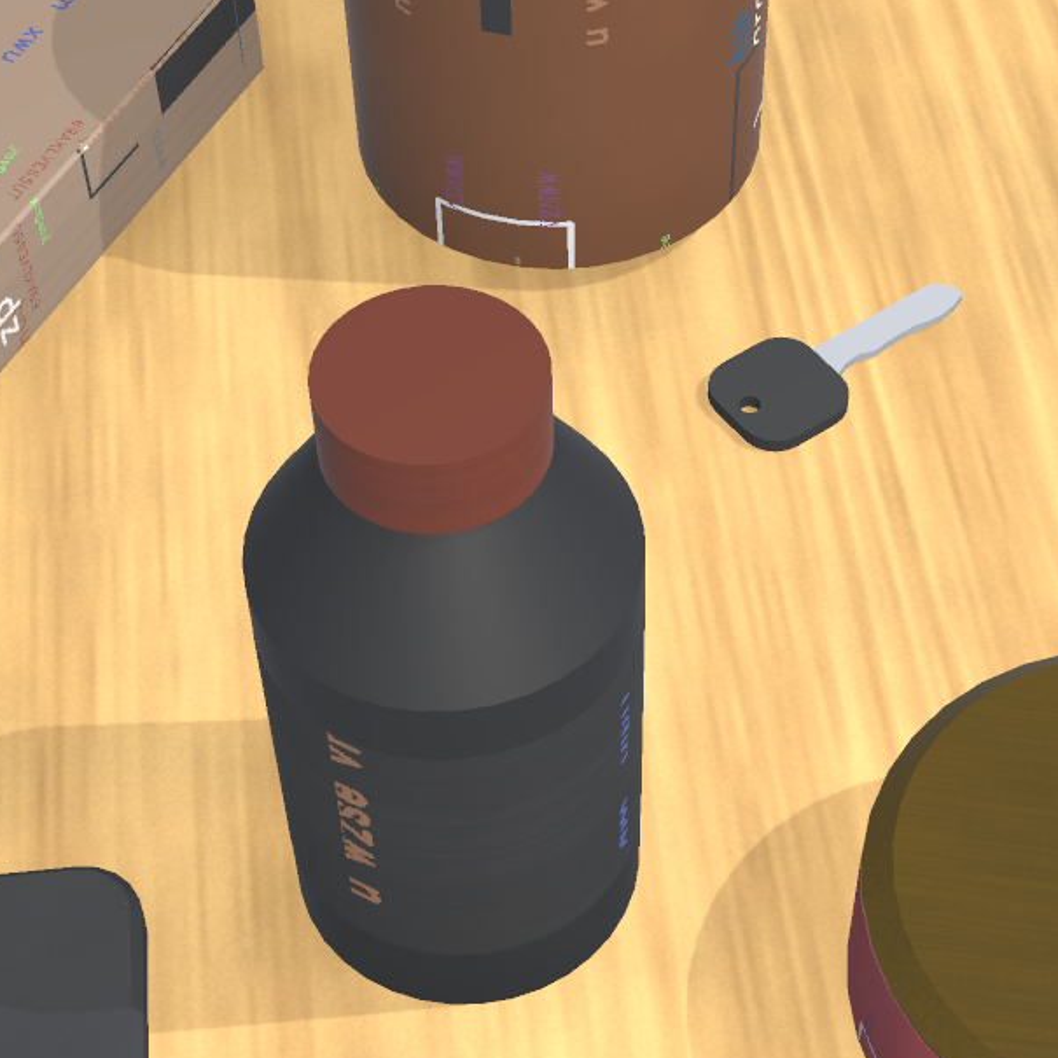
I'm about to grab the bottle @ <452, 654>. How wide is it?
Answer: Width-wise, the bottle @ <452, 654> comes in at 51 millimeters.
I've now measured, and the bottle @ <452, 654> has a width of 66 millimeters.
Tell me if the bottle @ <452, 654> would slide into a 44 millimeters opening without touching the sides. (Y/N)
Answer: N
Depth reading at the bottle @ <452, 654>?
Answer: The depth of the bottle @ <452, 654> is 408 millimeters.
